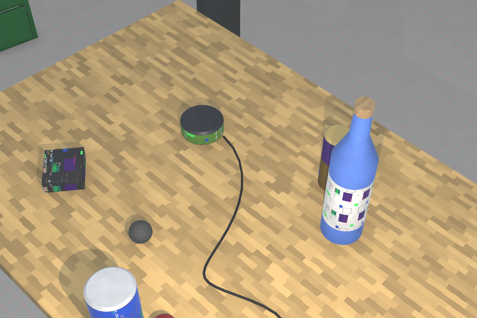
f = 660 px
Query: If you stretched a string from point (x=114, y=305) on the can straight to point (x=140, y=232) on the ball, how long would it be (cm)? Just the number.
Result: 19.6
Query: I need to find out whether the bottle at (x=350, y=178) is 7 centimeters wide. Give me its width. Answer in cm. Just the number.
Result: 7.2
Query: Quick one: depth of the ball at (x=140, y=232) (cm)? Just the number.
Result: 109.5
